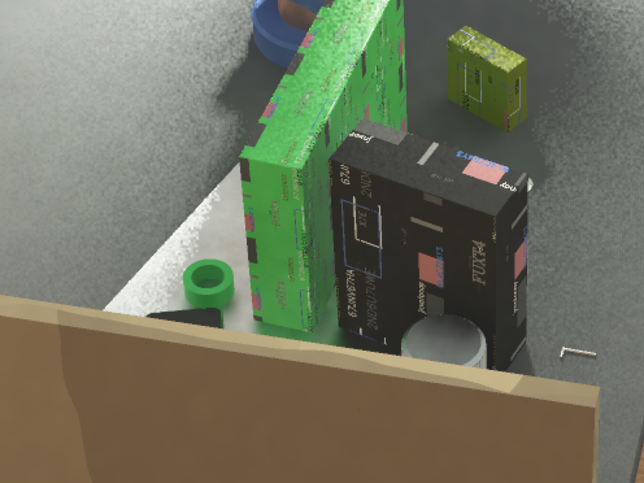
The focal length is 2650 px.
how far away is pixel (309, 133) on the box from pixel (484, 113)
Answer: 1.2 feet.
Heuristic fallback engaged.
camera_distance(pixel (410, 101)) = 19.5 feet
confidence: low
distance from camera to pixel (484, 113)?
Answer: 8.8 feet.
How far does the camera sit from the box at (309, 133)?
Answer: 7.8 feet.
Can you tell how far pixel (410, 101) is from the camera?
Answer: 8.9 feet.
